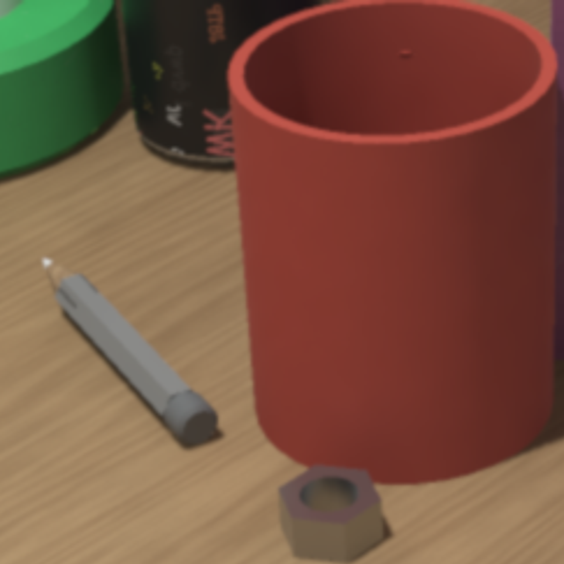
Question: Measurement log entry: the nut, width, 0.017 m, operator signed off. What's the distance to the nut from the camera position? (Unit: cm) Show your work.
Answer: Real size ≈ 1.7 cm (your figure)
Opposite edges: (279, 514), (381, 514)
Apparent size = 381 − 279 = 102 px
Focal length ≈ 2390 px
Depth = focal length × real size / apparent size = 2390 × 1.7 / 102 = 39.8 cm
